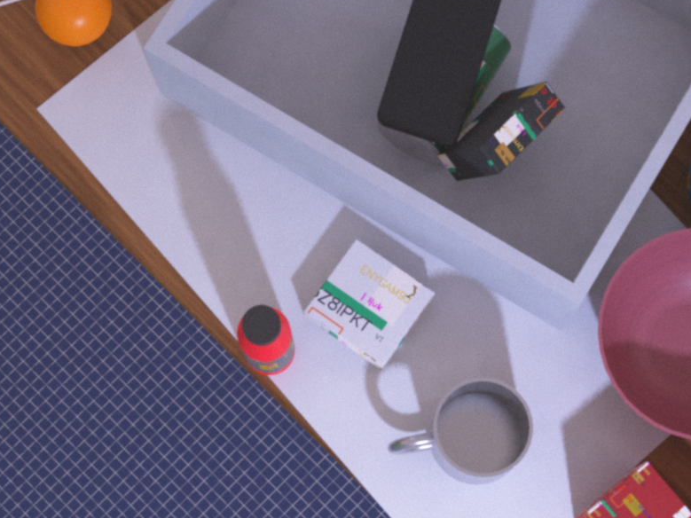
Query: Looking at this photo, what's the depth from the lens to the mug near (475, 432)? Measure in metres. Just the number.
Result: 1.4
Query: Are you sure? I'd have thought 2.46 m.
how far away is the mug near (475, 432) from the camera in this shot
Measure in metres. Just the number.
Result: 1.4
